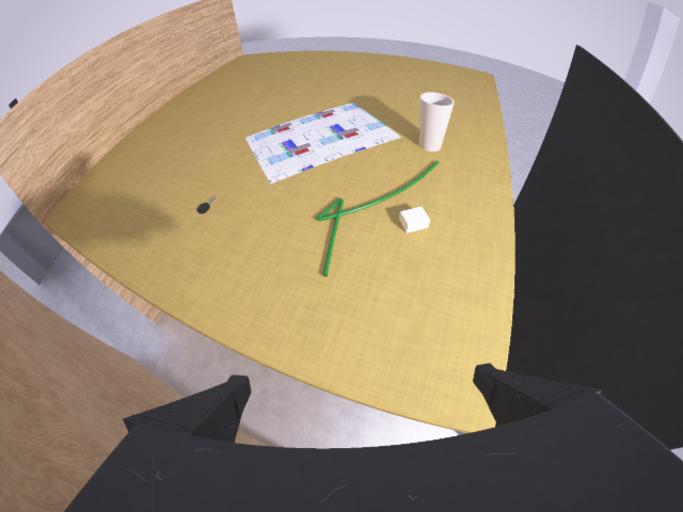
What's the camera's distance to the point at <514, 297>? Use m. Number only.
1.022
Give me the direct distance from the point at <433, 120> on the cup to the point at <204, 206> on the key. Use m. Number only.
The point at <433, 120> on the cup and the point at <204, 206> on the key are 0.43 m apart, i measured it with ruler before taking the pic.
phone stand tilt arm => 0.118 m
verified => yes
0.43
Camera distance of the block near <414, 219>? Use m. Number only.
0.392
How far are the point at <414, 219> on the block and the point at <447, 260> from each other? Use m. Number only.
0.074
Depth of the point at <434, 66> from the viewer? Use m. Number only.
0.821
